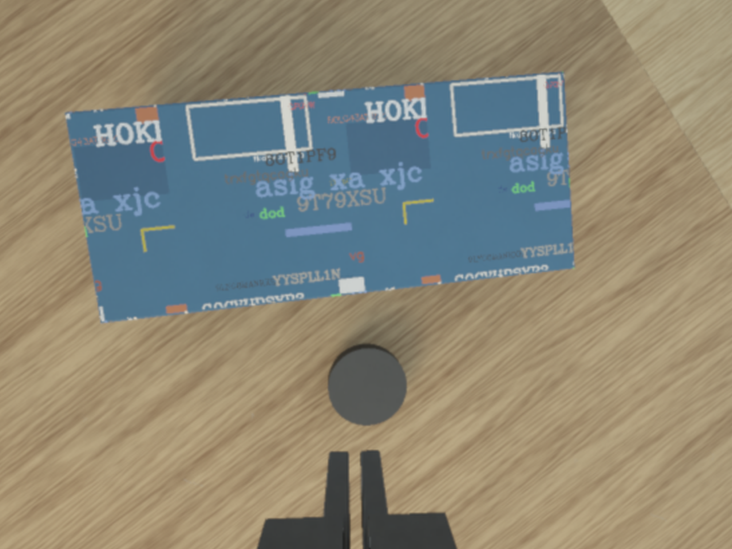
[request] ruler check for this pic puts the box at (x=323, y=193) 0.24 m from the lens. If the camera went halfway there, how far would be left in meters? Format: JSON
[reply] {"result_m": 0.12}
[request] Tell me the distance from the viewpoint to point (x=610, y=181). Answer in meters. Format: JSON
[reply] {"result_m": 0.338}
